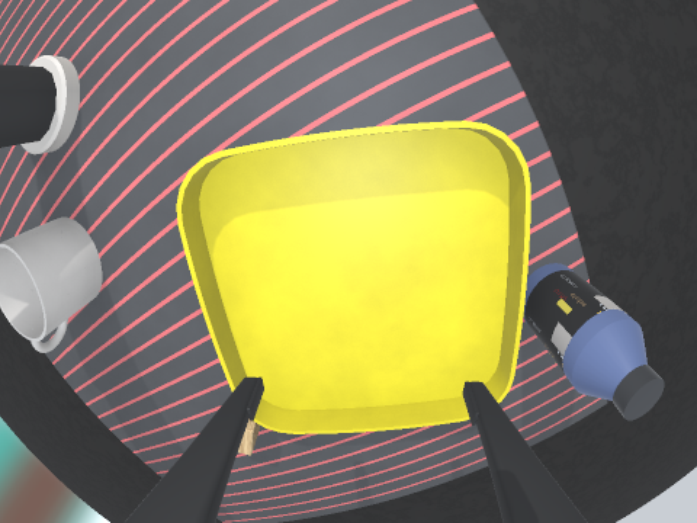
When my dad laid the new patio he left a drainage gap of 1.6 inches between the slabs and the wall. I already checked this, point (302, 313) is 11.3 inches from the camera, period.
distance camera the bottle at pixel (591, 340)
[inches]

6.8 inches

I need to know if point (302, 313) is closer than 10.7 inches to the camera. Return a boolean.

false

